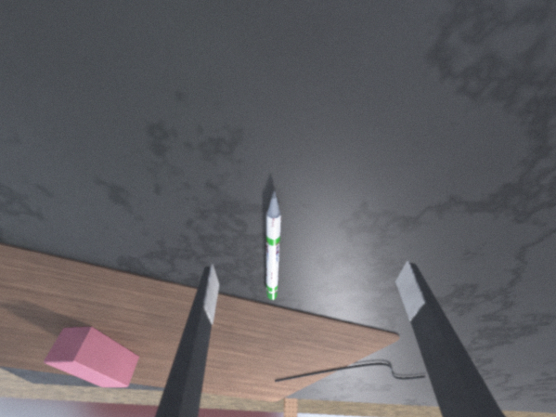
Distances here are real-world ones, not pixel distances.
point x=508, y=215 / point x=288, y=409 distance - 243 centimeters.
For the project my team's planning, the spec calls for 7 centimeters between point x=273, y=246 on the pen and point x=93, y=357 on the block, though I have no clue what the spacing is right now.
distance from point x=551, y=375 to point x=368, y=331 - 33 centimeters.
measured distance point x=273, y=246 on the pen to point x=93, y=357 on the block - 28 centimeters.
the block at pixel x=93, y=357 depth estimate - 31 centimeters.
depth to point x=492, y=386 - 43 centimeters.
